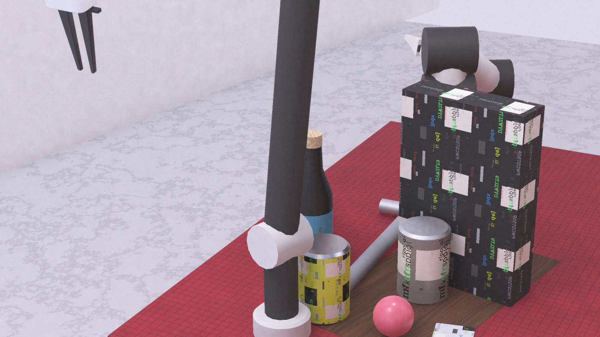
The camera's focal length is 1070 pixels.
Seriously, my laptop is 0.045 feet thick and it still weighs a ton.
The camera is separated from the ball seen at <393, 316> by 4.6 feet.
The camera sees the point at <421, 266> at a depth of 4.9 feet.
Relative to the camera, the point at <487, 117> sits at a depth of 4.7 feet.
